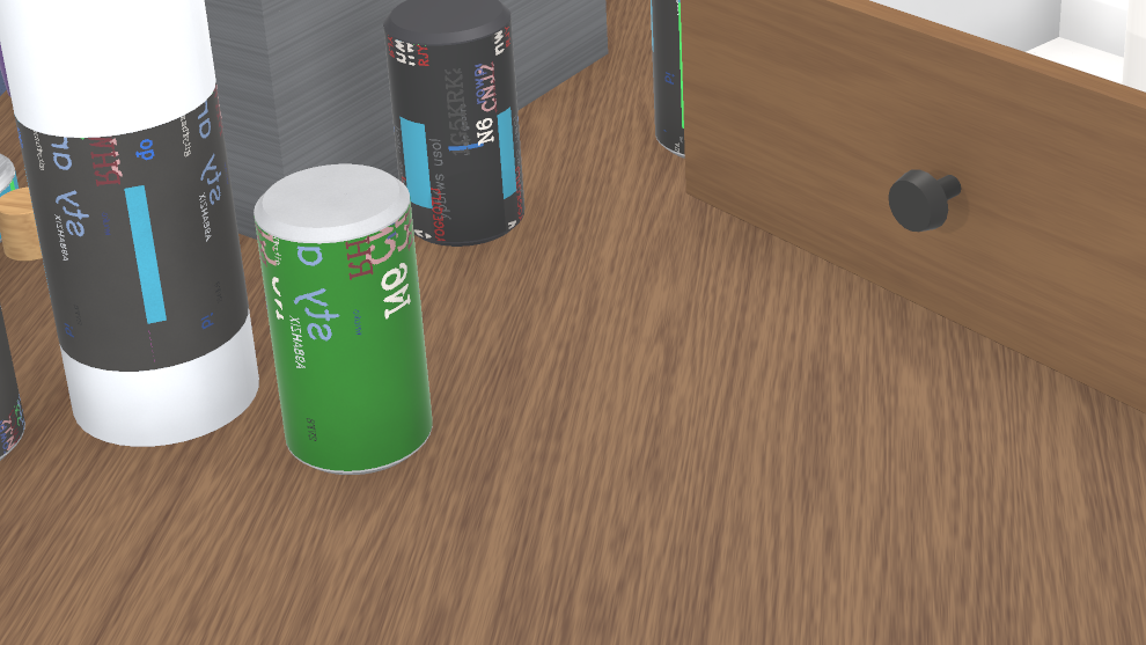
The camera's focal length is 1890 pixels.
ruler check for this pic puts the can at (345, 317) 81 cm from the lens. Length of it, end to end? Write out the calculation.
Distance ≈ 81.0 cm (your figure)
Edge pixels: (326, 166), (369, 472)
Size in the image = sqrt((369 - 326)^2 + (472 - 166)^2) = 309 px
True size = distance * size in the image / focal length = 81.0 * 309 / 1890 = 13.2 cm
